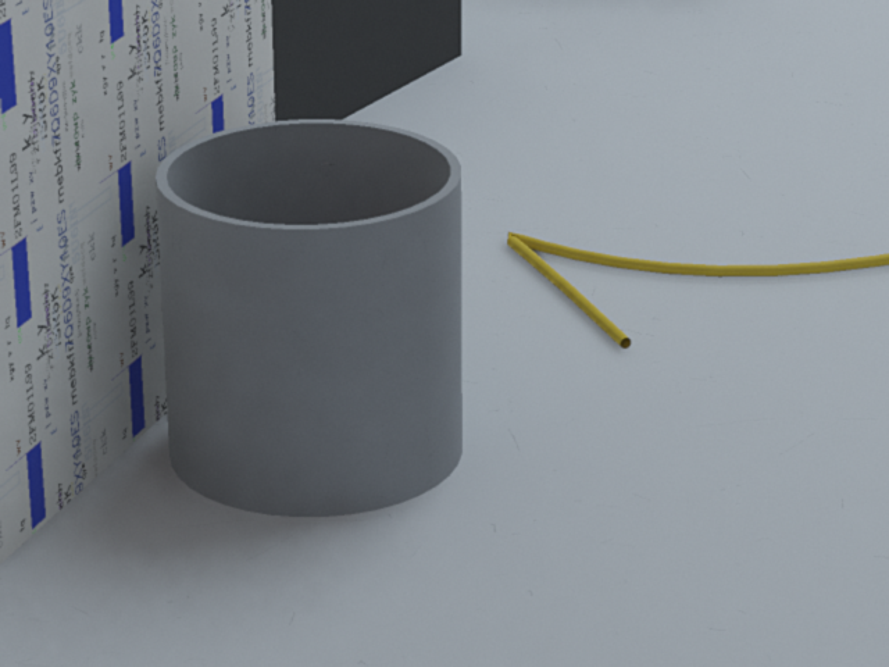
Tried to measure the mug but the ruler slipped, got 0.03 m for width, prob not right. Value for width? About 0.08 m.
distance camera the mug About 0.78 m.
